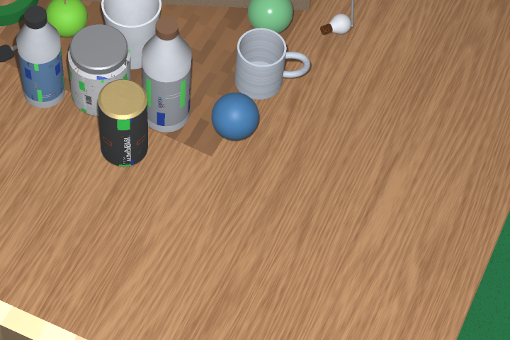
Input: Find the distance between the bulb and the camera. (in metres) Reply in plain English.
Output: Measured from the camera, the bulb is 2.01 m away.
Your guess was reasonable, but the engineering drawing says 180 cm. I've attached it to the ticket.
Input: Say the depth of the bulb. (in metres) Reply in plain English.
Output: The camera depth at the bulb is 1.8 m.
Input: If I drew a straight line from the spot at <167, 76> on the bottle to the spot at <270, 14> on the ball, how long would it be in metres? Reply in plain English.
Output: Going straight from the spot at <167, 76> on the bottle to the spot at <270, 14> on the ball covers 0.21 m.
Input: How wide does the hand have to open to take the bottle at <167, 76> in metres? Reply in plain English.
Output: The true width of the bottle at <167, 76> is 0.06 m.
